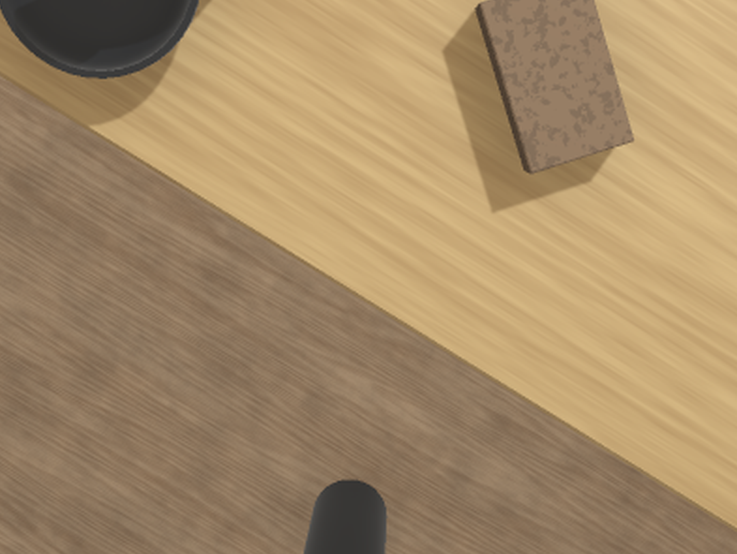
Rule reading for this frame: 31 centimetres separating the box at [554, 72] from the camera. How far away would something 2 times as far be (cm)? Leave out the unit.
62
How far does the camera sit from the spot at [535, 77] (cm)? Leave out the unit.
31
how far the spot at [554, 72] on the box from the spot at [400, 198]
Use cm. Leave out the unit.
6.7
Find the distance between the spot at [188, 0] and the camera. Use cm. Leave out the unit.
31.8
